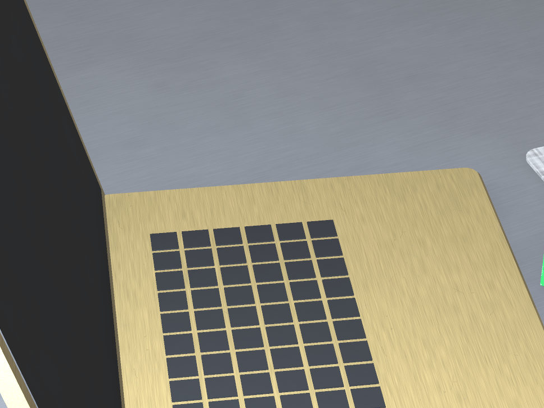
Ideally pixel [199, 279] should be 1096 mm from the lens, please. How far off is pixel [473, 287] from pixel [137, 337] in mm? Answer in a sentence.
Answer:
Taking depth into account, pixel [137, 337] and pixel [473, 287] are 196 mm apart.
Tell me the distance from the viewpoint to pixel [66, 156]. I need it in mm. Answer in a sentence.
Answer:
Relative to the camera, pixel [66, 156] sits at a depth of 932 mm.
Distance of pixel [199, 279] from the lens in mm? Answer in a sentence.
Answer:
The distance between the lens and pixel [199, 279] is 968 mm.
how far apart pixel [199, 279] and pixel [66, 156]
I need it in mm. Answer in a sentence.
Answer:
As the crow flies, pixel [199, 279] to pixel [66, 156] is 107 mm.
